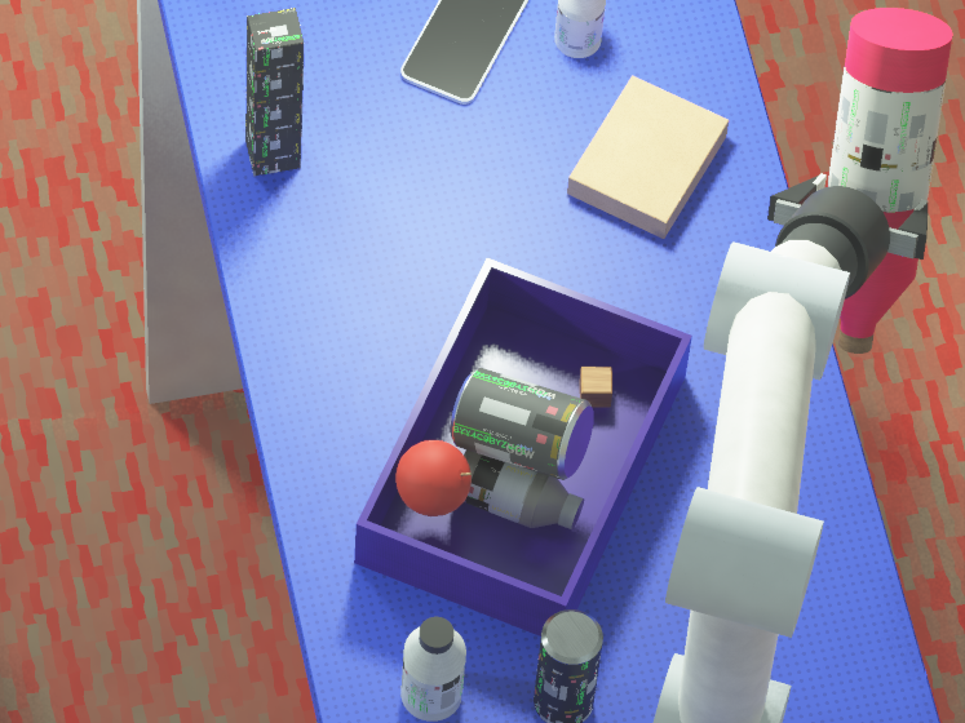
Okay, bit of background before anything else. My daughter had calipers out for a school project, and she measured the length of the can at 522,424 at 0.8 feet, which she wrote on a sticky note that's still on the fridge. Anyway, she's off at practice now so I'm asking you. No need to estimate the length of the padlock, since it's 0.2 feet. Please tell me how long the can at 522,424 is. 0.8 feet.
